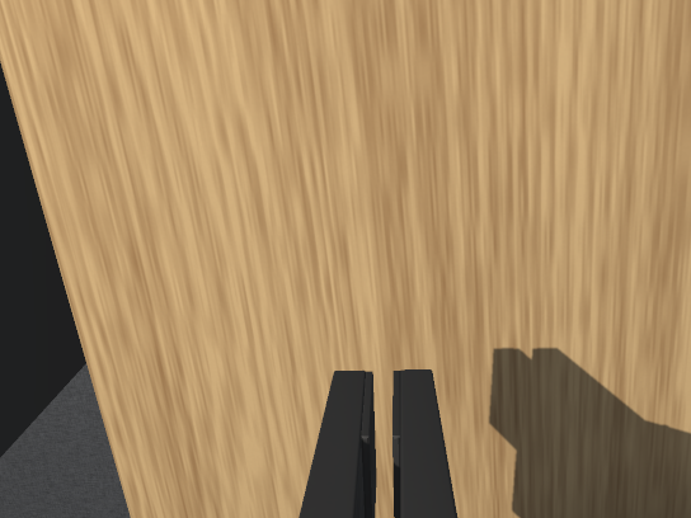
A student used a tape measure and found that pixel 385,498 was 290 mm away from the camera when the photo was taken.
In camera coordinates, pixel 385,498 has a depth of 290 mm.
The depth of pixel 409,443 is 137 mm.
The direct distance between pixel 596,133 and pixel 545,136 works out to 16 mm.
